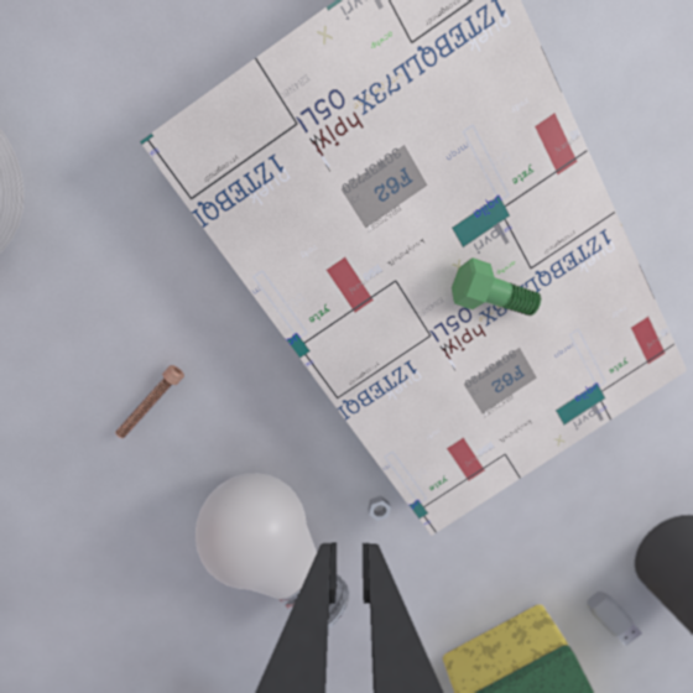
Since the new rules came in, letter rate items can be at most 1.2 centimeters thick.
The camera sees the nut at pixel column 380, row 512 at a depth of 24 centimeters.
